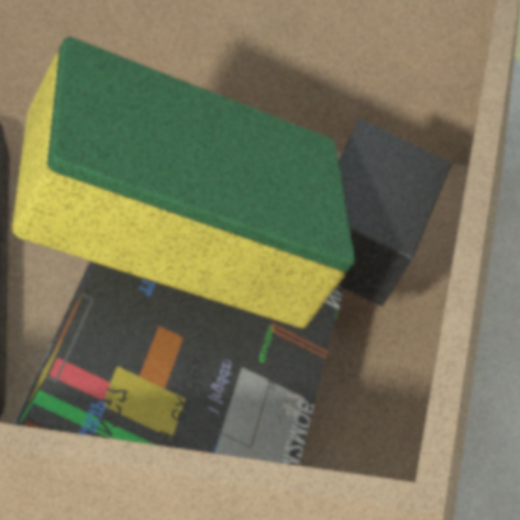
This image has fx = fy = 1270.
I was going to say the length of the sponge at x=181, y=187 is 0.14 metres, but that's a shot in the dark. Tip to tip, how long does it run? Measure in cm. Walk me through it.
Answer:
Distance from the camera ≈ 44.7 cm
Opposite edges: (26, 131), (351, 239)
Size in pixels = sqrt((351 - 26)^2 + (239 - 131)^2) = 342 px
Real size = distance from the camera * size in pixels / focal length = 44.7 * 342 / 1270 = 12.0 cm
